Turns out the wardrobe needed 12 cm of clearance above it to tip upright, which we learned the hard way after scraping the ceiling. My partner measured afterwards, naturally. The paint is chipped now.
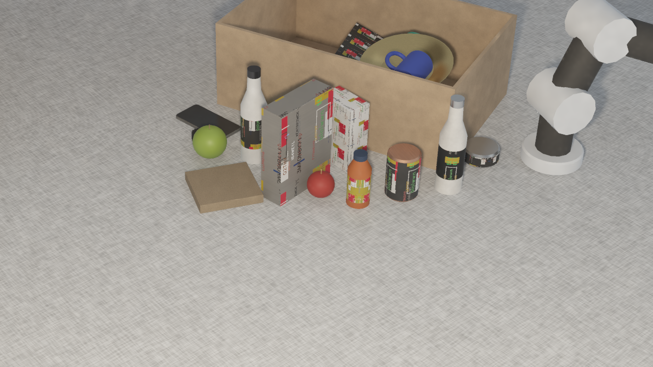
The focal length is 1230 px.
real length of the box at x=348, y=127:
16 cm.
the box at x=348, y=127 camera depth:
269 cm.
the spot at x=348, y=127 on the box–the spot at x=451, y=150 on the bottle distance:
23 cm.
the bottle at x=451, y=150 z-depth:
264 cm.
